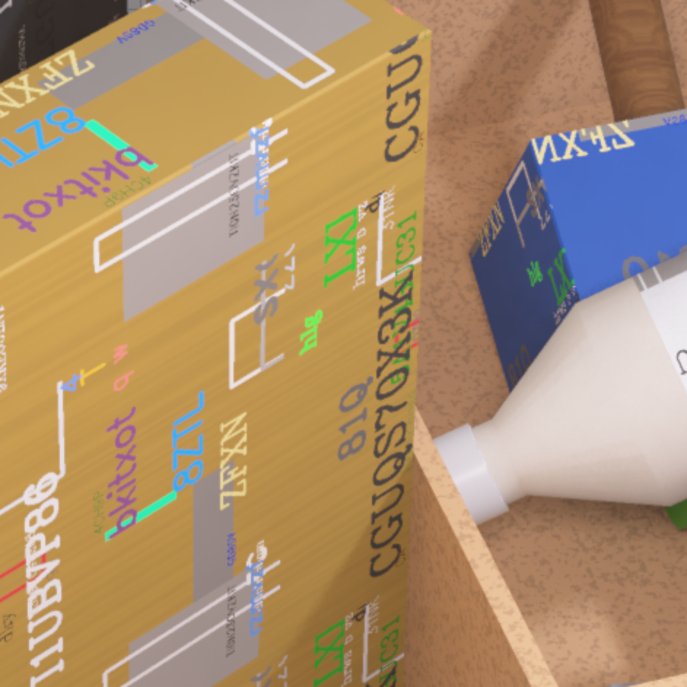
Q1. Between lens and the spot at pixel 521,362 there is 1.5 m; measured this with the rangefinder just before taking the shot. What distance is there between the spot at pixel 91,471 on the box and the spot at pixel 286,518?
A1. 0.1 m

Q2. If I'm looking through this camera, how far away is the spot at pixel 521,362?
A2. The camera is 1.5 m from the spot at pixel 521,362.

